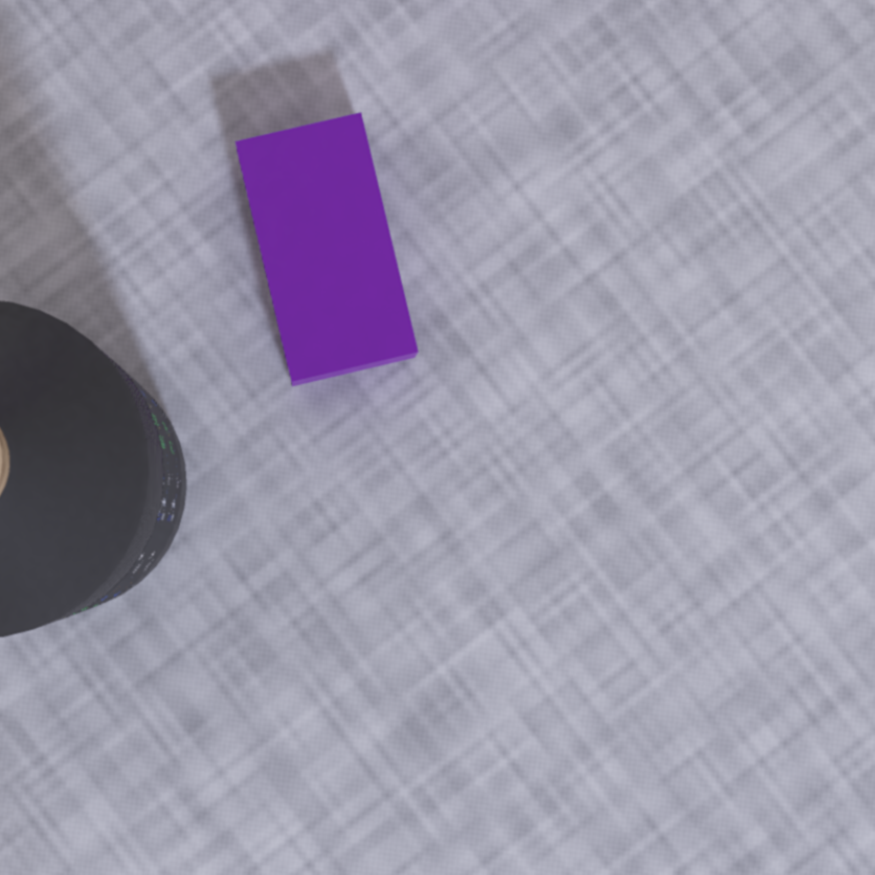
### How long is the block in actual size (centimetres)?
8.5 cm

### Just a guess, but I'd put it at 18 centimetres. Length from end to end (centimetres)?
8.5 cm

